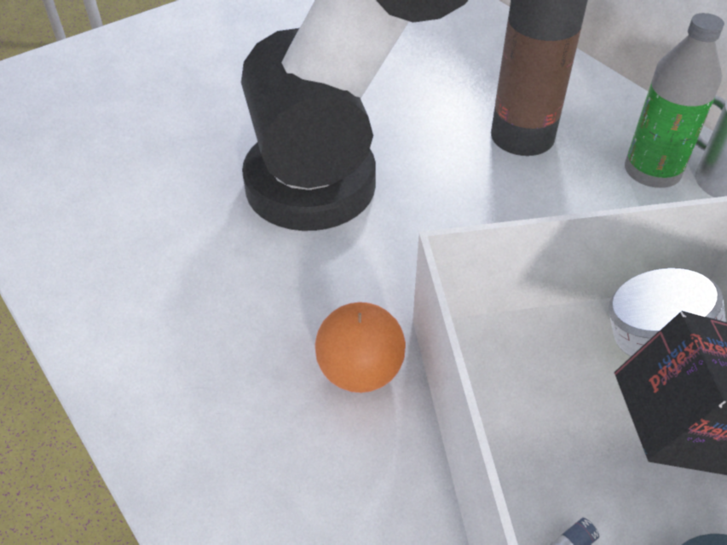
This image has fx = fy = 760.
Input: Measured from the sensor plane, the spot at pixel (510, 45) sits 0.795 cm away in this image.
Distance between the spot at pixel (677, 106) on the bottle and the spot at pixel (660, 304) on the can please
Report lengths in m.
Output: ~0.269 m.
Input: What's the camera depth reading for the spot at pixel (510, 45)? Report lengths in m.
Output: 0.795 cm can't be right. It looks like about 0.795 m.
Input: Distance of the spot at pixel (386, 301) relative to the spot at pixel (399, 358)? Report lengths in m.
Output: ~0.108 m.
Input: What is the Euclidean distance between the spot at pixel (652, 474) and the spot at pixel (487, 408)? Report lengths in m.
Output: ~0.142 m.
